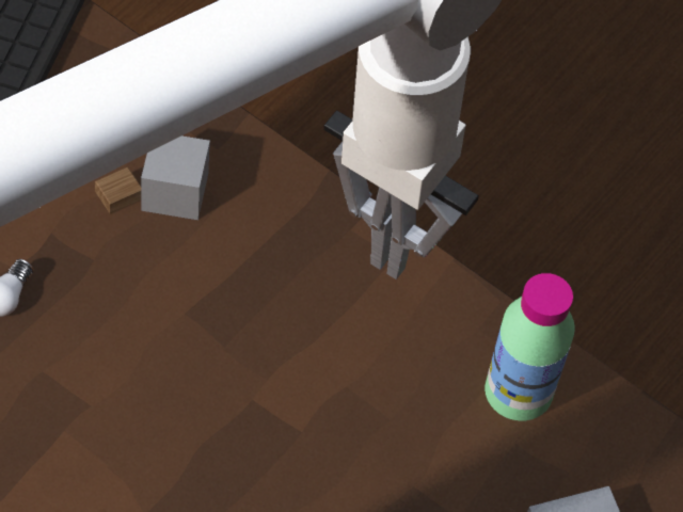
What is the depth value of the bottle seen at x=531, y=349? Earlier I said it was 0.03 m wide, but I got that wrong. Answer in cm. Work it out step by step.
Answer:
Physical size ≈ 4.3 cm
Edges: (499, 337), (565, 356)
Apparent size = √((565 - 499)² + (356 - 337)²) = 69 px
Focal length ≈ 2110 px
Depth = focal length × physical size / apparent size = 2110 × 4.3 / 69 = 131.5 cm
